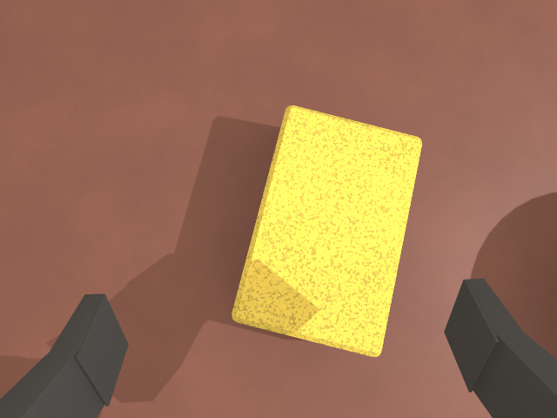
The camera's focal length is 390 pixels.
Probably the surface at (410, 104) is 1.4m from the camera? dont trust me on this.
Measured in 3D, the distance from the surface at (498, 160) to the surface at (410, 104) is 0.051m.
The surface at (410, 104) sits 0.194m from the camera.
